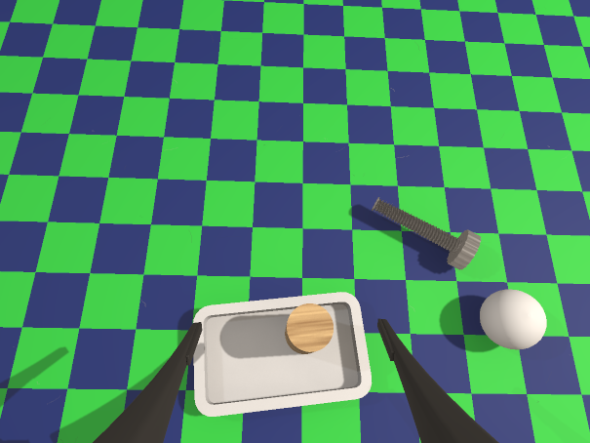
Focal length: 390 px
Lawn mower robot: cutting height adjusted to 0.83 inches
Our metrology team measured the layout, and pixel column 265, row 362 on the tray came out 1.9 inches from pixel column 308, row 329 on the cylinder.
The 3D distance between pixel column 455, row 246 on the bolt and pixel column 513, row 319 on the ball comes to 2 inches.
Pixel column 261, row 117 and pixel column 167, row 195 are 3.4 inches apart.
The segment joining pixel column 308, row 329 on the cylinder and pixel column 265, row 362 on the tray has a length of 1.9 inches.
